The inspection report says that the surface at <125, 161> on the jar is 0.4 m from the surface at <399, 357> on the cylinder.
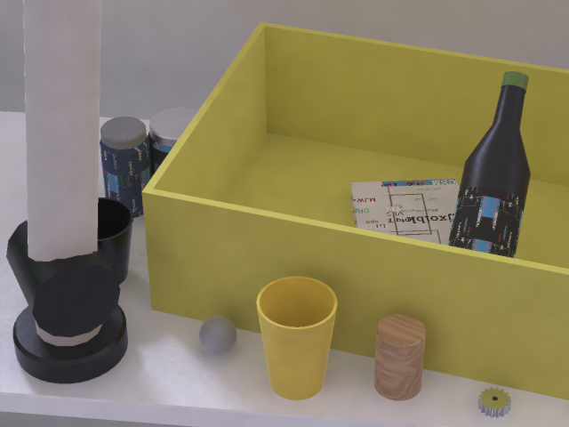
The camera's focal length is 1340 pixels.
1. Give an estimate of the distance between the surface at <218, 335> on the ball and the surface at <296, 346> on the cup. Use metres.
0.1
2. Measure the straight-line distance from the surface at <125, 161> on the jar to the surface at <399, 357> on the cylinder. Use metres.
0.4
